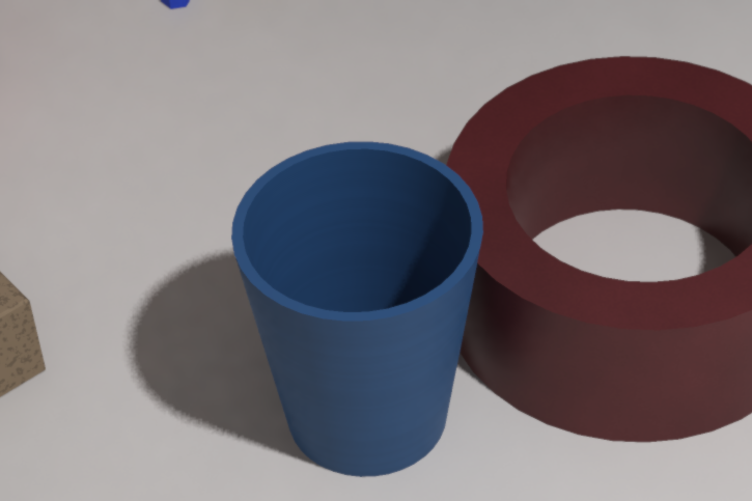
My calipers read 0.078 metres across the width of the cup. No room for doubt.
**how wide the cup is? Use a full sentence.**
The physical width of the cup comes out to 0.078 metres.

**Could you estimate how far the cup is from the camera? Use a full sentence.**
The distance from the camera to the cup is 0.74 metres.

